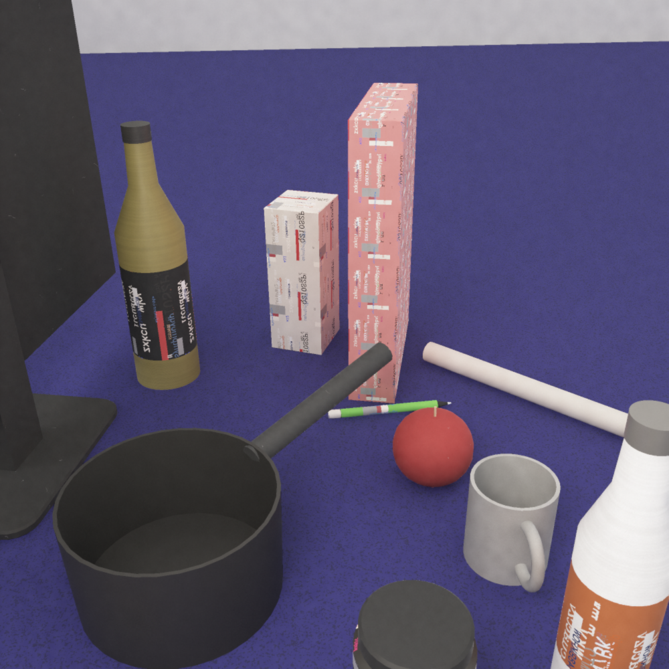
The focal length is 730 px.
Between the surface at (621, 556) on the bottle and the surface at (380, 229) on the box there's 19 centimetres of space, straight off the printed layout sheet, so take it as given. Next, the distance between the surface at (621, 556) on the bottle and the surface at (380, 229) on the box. 19 centimetres.
